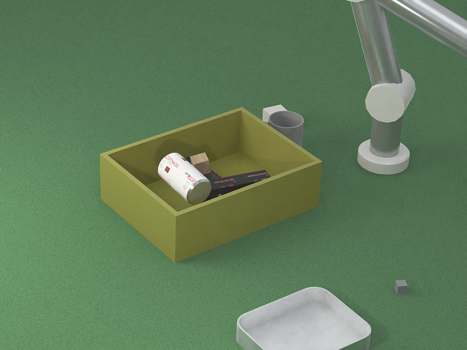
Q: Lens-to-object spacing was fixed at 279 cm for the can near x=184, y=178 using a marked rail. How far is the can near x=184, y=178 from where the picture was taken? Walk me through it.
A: Depth = 279.0 cm (as stated)
So the depth is 279.0 cm.
